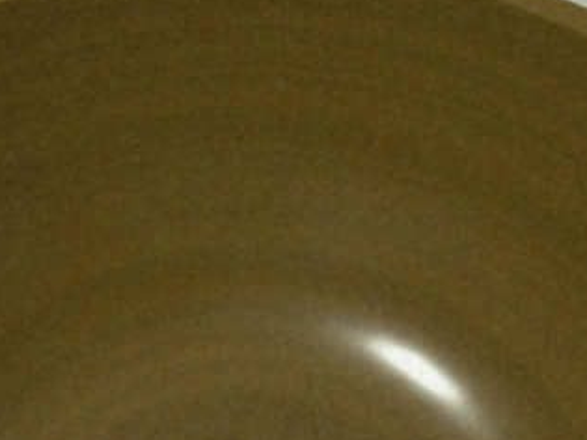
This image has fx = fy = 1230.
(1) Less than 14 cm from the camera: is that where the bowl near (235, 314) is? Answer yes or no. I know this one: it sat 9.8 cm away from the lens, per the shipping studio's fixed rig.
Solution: Yes.
